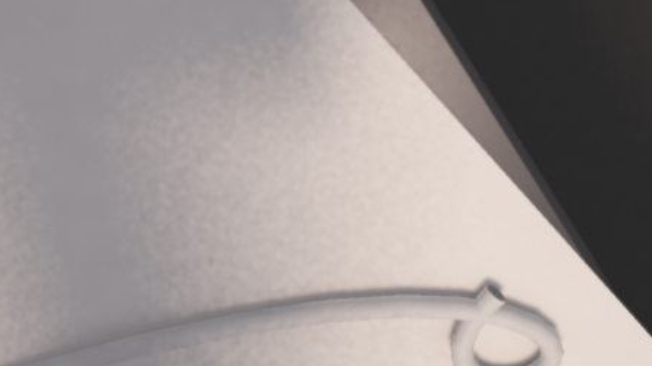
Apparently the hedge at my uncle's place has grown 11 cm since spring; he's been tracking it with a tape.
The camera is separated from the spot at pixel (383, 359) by 21.4 cm.
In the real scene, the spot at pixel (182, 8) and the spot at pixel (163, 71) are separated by 1.5 cm, point to point.
